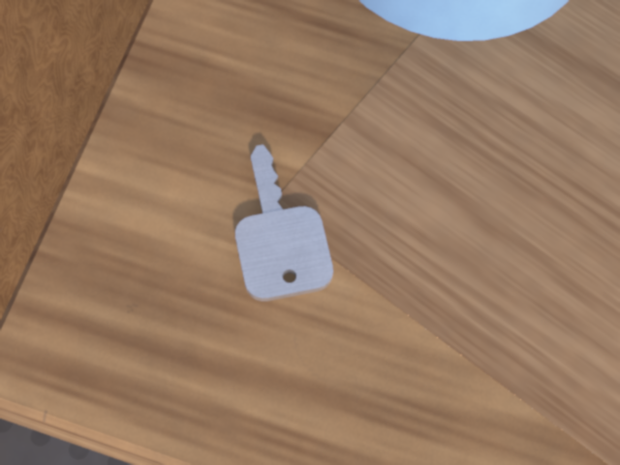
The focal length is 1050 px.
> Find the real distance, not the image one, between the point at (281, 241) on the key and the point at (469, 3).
The distance is about 89 mm.
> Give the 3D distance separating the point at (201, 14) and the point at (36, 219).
Roughly 626 mm.
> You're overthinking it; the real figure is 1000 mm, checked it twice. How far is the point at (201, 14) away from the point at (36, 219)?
I get 1000 mm.
